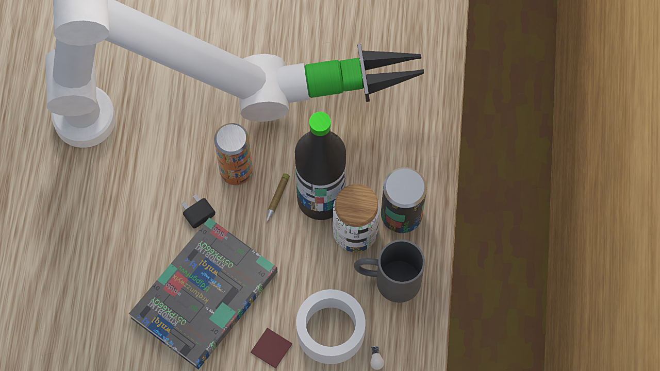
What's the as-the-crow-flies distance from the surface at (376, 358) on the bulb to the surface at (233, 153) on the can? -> I get 38 centimetres.
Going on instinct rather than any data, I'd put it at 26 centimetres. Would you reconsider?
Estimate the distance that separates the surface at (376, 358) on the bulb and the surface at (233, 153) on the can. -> approx 38 centimetres
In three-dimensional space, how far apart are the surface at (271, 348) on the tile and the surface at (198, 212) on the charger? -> roughly 25 centimetres
